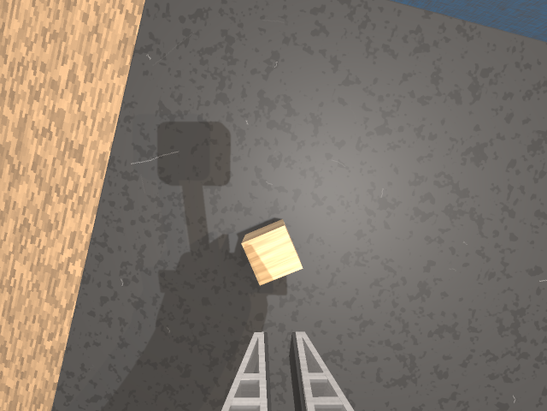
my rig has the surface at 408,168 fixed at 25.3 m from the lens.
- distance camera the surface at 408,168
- 25.3 m can't be right. It looks like about 25.3 cm.
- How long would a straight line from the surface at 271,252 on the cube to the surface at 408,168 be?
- ~13.2 cm.
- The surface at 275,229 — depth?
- ~22.2 cm.
